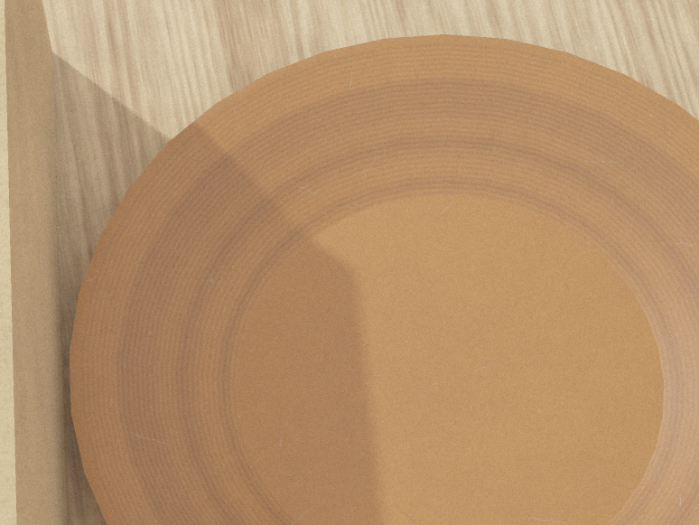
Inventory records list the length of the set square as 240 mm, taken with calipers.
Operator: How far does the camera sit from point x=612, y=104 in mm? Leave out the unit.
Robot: 643
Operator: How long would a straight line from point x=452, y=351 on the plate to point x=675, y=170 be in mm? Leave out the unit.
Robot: 82
